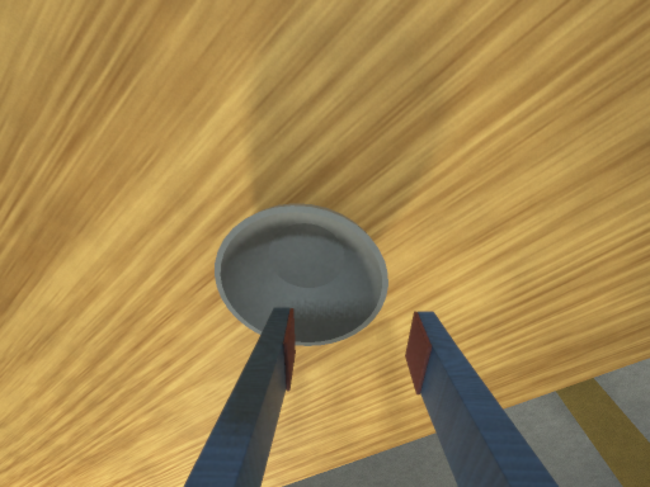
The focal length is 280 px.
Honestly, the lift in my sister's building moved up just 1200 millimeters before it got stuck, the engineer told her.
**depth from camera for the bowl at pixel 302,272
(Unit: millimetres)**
The depth is 170 mm.

